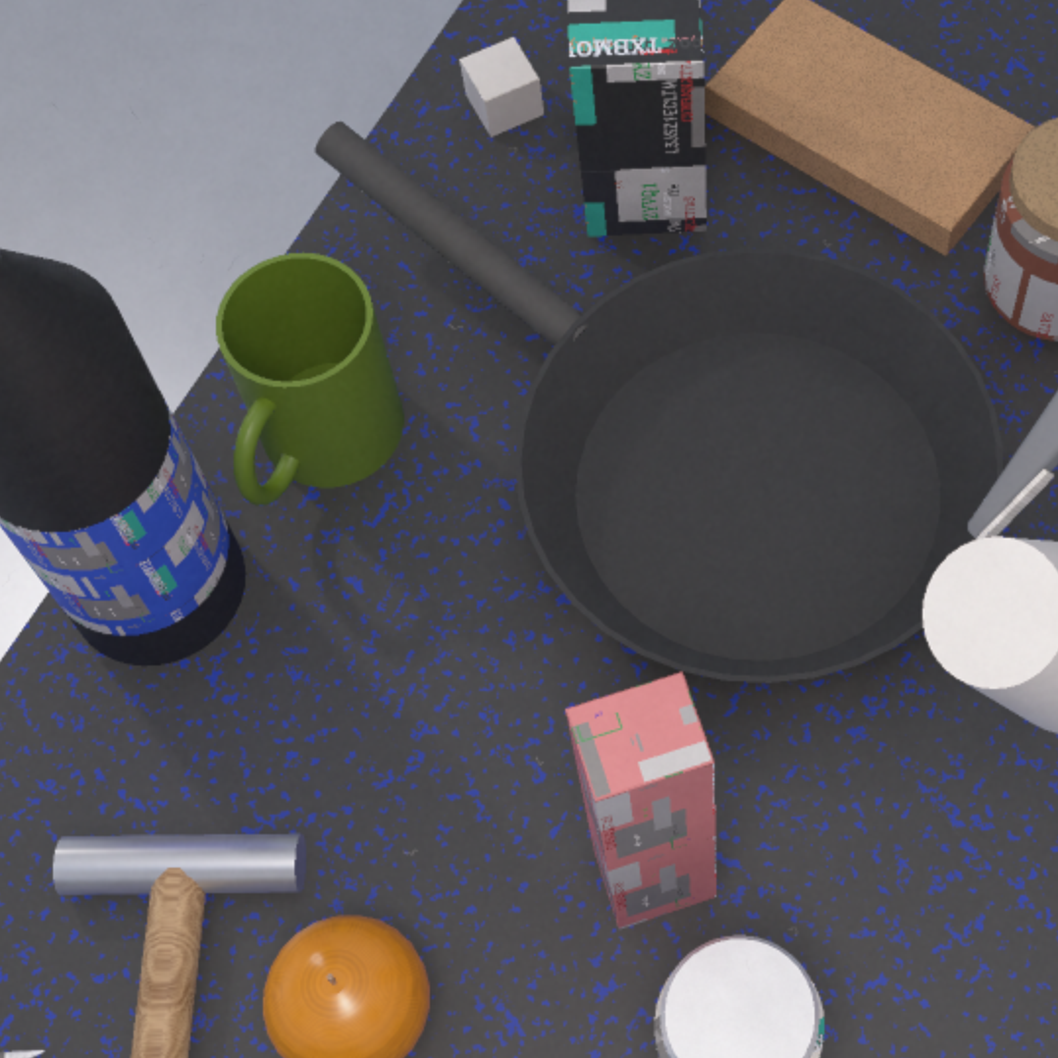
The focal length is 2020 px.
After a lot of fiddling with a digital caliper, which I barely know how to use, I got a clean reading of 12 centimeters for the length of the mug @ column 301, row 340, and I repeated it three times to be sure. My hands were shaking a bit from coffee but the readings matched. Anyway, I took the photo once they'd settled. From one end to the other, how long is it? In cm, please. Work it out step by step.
True span = 12.0 cm (given)
There's nothing to calculate: the length is 12.0 cm.
